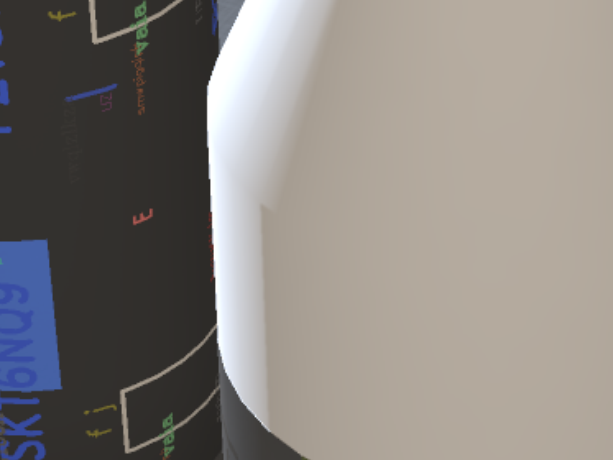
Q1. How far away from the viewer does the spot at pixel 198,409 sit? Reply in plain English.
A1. That's 22 inches.

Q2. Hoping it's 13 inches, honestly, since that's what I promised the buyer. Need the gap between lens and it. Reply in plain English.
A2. Estimated at 22 inches.

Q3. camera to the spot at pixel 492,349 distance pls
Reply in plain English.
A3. I'd estimate 13 inches.

